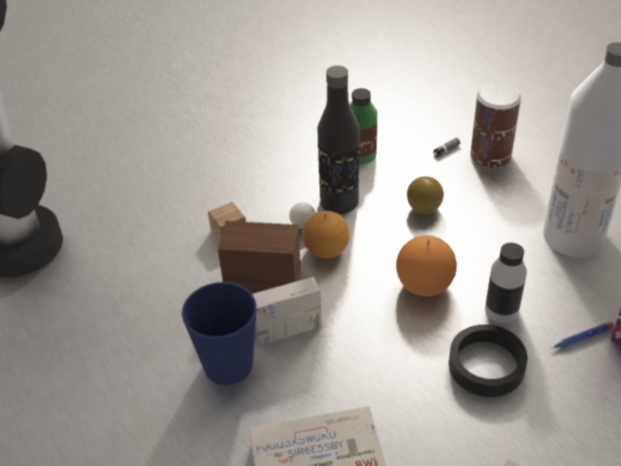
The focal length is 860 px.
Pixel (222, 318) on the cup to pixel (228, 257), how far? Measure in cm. 9.1 centimeters
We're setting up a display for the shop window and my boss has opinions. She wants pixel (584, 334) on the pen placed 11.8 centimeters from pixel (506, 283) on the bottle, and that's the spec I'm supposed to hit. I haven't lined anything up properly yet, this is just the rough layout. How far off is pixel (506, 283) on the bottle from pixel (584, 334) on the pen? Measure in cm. 12.6 centimeters
